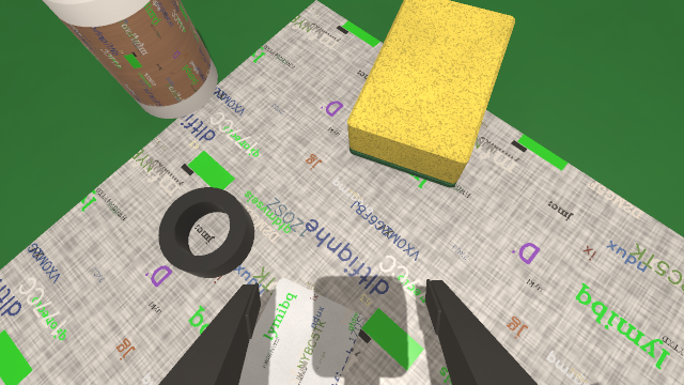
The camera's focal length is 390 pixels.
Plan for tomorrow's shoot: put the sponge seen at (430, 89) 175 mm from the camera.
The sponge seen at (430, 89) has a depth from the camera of 227 mm.
